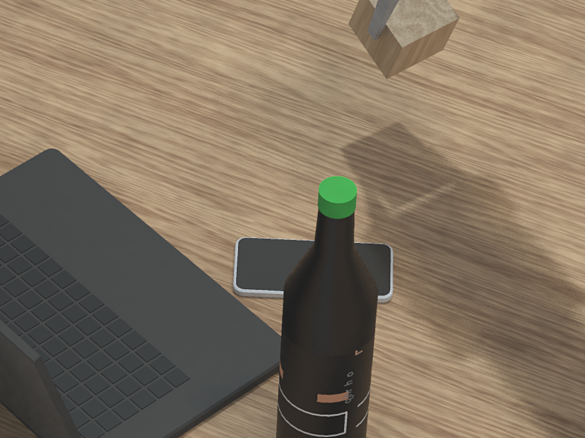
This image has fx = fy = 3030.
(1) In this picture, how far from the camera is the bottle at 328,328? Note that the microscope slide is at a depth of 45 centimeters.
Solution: About 240 centimeters
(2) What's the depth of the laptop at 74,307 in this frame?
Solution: About 264 centimeters
